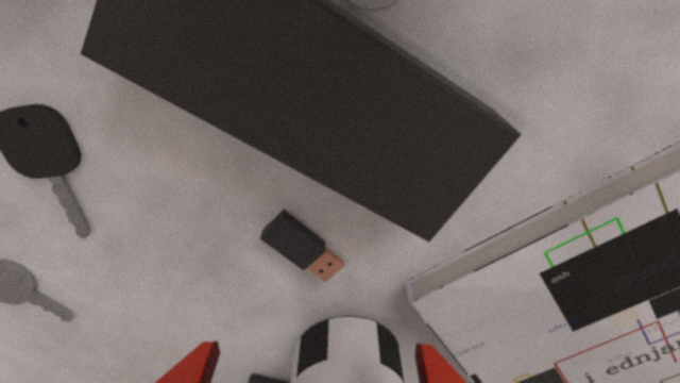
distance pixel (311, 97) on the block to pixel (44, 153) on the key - 0.112 m
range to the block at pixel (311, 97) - 0.123 m
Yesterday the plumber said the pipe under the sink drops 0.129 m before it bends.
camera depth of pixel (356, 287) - 0.194 m
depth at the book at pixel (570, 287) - 0.174 m
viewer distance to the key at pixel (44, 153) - 0.159 m
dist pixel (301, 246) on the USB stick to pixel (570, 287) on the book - 0.114 m
